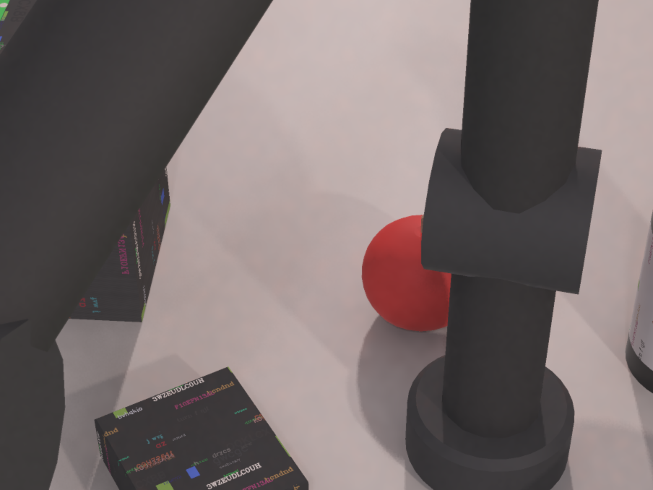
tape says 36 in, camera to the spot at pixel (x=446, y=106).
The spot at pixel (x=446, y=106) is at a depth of 36 in.
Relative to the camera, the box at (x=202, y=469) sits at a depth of 25.5 in.
